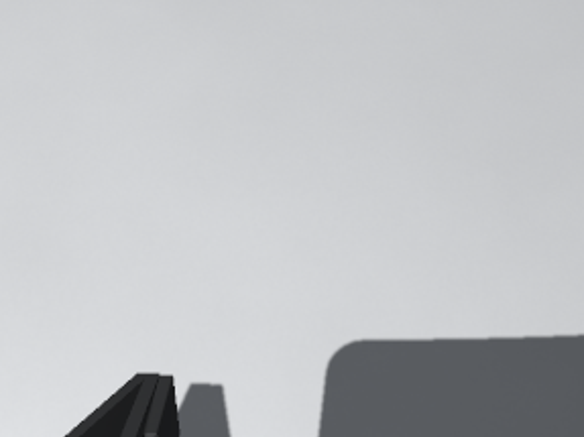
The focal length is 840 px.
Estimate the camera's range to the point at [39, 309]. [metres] 0.14
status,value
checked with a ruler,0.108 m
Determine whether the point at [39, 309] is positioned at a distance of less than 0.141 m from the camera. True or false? True.
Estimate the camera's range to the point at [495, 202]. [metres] 0.118
